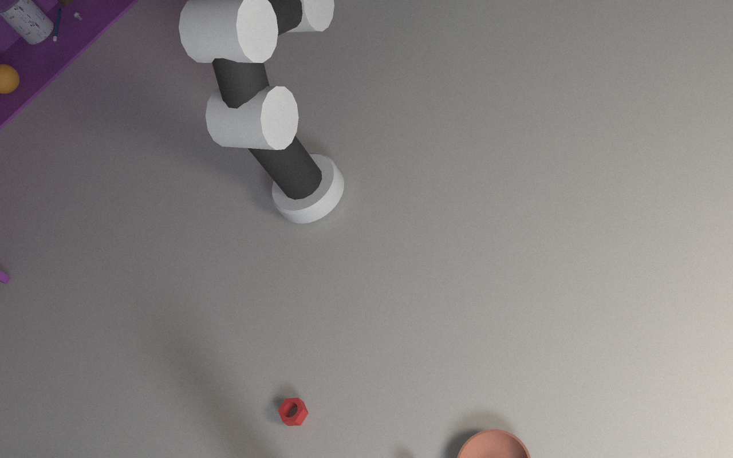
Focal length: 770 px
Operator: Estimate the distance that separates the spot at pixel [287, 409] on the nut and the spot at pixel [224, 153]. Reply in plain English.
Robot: Roughly 51.7 cm.
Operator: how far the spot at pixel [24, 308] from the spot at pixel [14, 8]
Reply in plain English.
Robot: About 74.7 cm apart.
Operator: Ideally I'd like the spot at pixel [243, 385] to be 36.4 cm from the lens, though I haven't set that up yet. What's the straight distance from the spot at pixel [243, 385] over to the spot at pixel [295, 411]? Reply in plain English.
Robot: Around 9.8 cm, point to point.
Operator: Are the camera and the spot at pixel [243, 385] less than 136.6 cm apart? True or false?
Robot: True.
